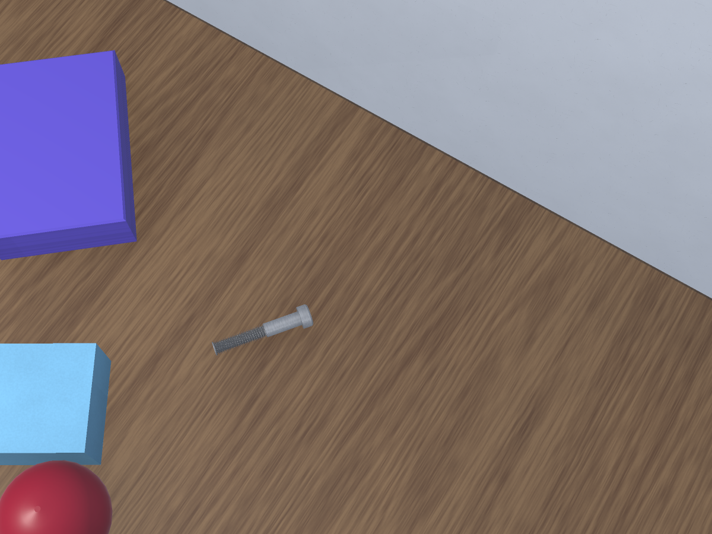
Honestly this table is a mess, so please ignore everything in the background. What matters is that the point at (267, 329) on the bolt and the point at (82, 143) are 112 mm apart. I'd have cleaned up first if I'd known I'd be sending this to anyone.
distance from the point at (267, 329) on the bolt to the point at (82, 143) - 112 mm.
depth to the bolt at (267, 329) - 371 mm.
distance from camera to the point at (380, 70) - 853 mm.
